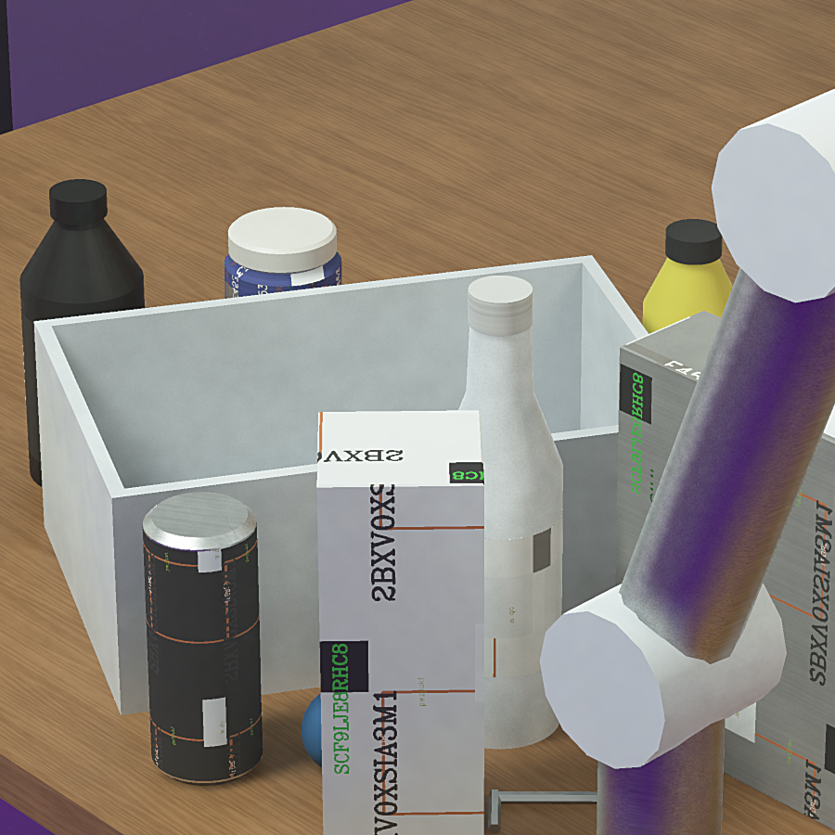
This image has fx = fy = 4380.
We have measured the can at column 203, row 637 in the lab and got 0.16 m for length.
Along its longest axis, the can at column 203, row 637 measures 0.16 m.
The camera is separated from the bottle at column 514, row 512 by 2.34 m.
